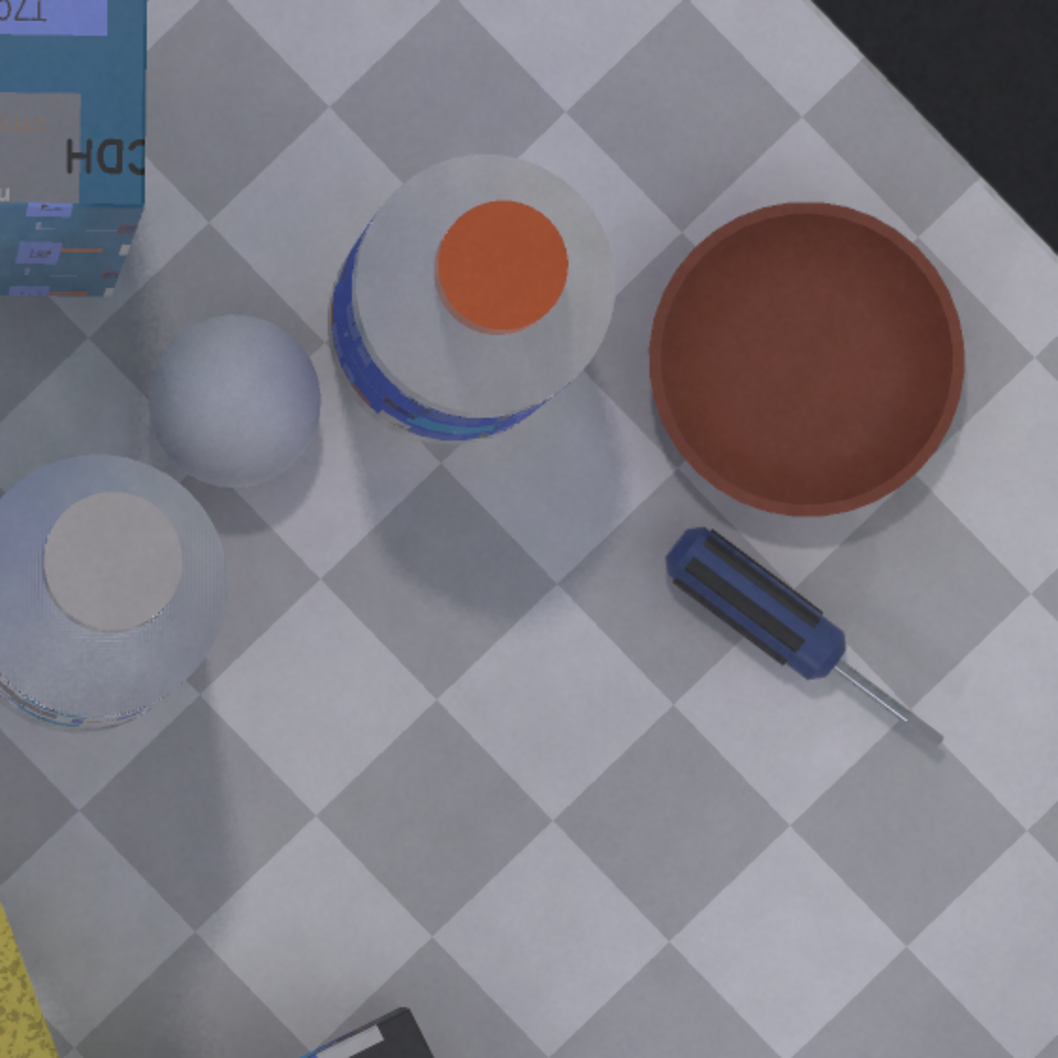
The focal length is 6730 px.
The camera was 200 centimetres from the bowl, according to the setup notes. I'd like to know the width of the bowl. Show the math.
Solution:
Distance from the camera = 200.0 cm (your figure)
Opposite edges: (650, 358), (962, 358)
Size in pixels = 962 − 650 = 312 px
Real size = distance from the camera × size in pixels ÷ focal length = 200.0 × 312 ÷ 6730 = 9.3 cm
